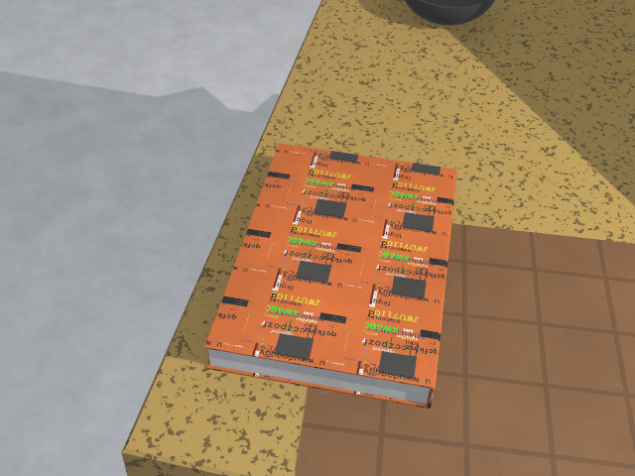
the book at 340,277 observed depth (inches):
19.2
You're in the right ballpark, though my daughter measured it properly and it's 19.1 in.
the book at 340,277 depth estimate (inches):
19.1
